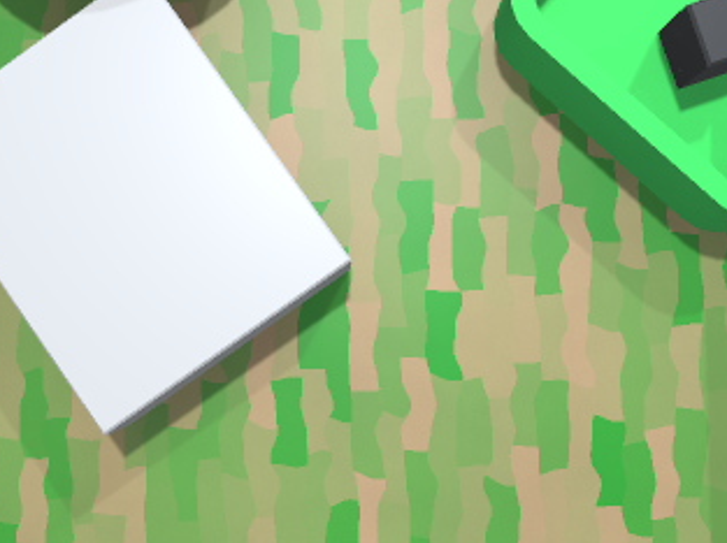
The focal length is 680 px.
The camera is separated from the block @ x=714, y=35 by 22 cm.
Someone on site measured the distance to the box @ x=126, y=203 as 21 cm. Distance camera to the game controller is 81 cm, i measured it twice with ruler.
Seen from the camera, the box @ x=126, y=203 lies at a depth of 21 cm.
